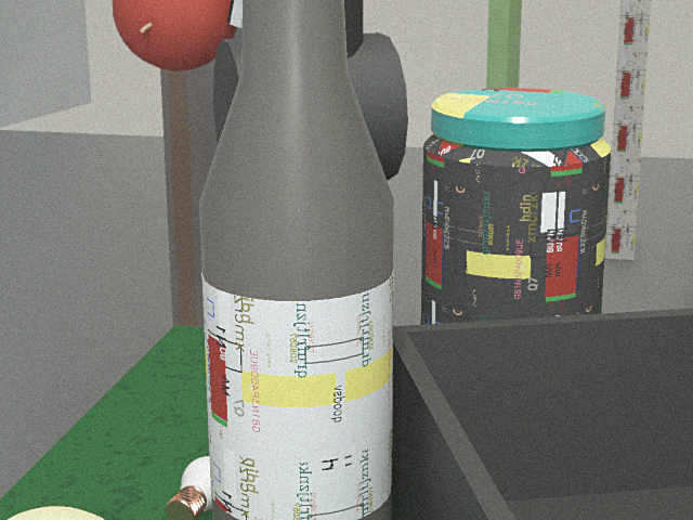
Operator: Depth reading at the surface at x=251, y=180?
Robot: 363mm
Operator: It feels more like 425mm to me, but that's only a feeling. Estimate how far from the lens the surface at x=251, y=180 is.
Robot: 363mm
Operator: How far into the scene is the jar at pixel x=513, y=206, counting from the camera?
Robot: 531mm
